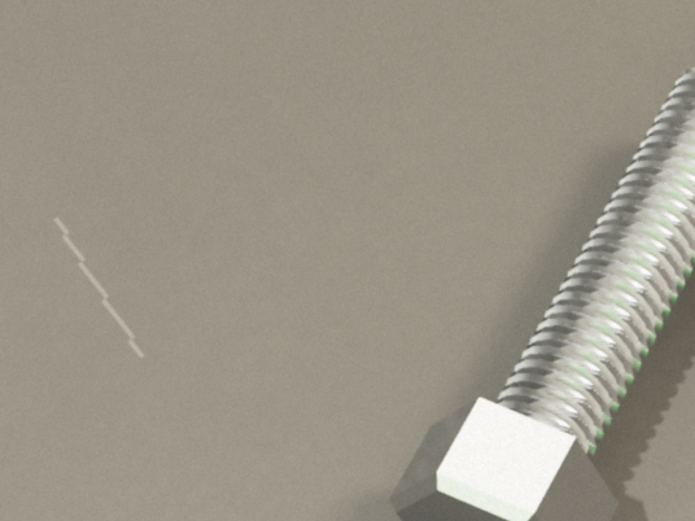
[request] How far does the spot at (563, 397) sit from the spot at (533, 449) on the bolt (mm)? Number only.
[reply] 14
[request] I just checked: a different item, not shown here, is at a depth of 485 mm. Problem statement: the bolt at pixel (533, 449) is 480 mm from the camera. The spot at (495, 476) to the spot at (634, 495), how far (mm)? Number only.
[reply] 34
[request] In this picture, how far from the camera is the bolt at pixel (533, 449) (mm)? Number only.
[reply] 480
